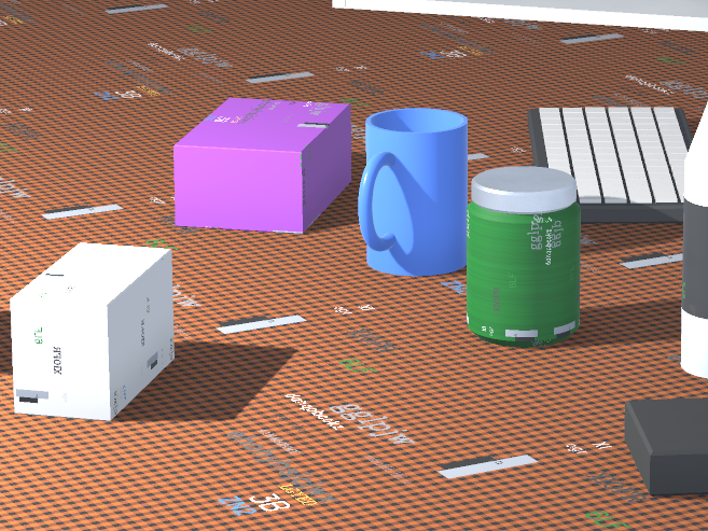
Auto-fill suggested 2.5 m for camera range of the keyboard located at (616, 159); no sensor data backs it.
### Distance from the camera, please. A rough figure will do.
Relative to the camera, the keyboard located at (616, 159) sits at a depth of 2.7 m.

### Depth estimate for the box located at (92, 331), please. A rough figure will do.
The z-distance from the camera to the box located at (92, 331) is 2.1 m.

